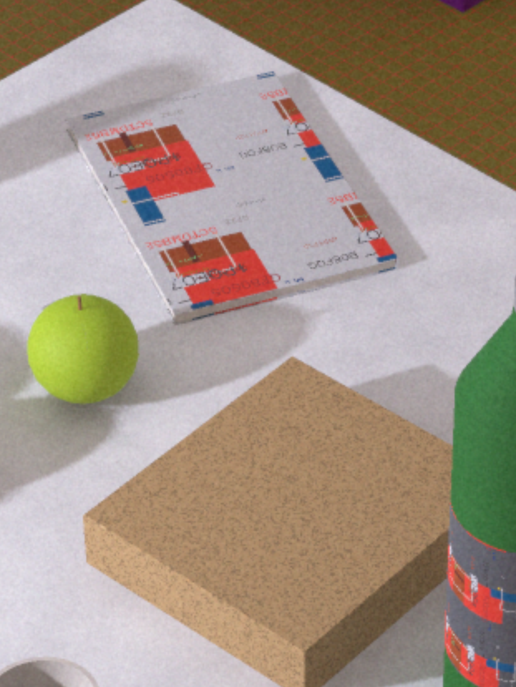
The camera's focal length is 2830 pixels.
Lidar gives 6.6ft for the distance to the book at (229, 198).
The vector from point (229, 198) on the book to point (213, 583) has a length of 1.4ft.
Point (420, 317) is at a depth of 6.3ft.
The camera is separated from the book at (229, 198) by 6.6ft.
